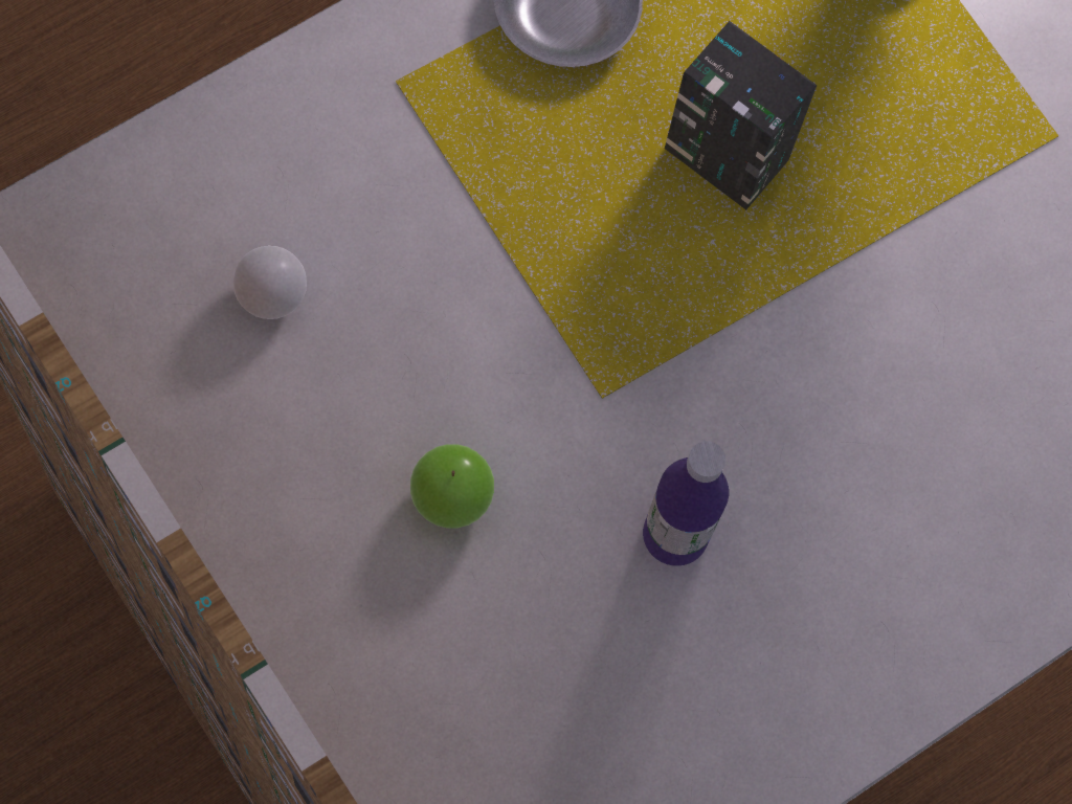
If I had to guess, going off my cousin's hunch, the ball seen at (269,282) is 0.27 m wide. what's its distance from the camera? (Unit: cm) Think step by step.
Real size ≈ 6.5 cm
Edge pixels: (233, 282), (306, 282)
Size in the image = 306 − 233 = 73 px
Focal length ≈ 2390 px
Distance from the camera = focal length × real size ÷ size in the image = 2390 × 6.5 ÷ 73 = 212.8 cm
